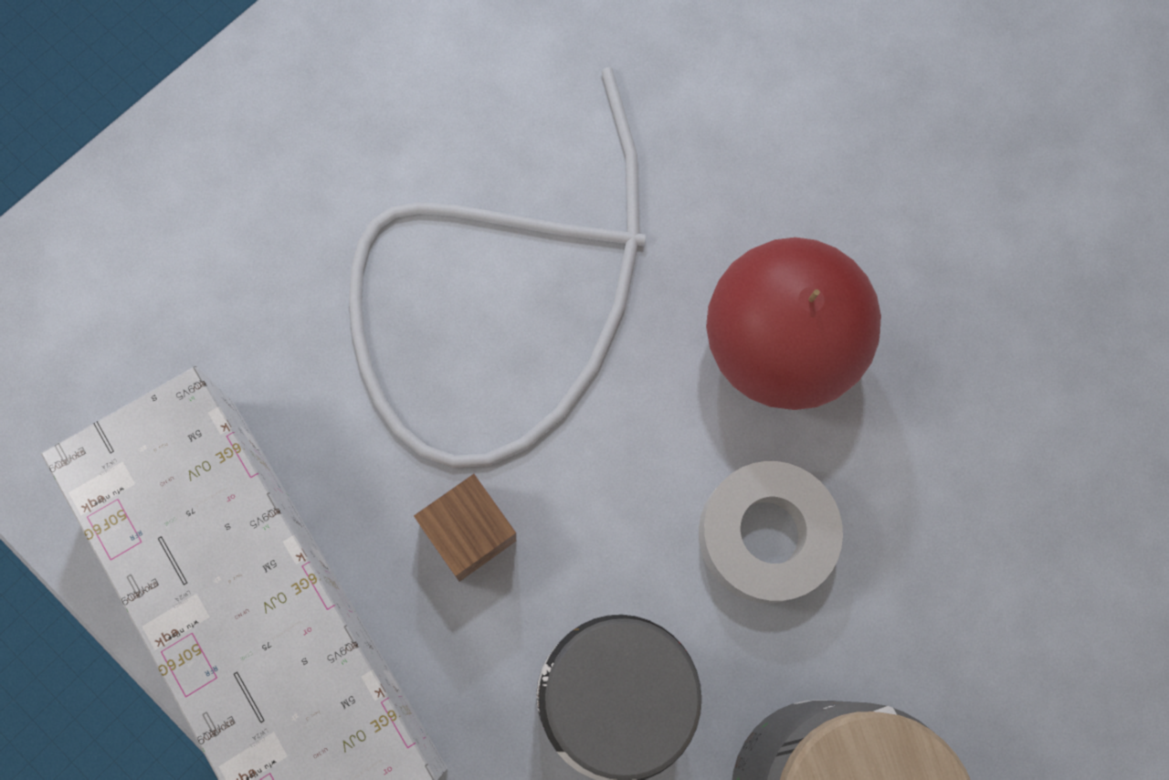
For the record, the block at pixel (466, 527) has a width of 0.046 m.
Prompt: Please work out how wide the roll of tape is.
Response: Approximately 0.094 m

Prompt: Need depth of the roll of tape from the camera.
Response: Approximately 0.782 m

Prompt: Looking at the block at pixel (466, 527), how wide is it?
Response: 0.046 m

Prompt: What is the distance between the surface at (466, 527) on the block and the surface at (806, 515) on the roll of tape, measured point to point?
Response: Approximately 0.223 m

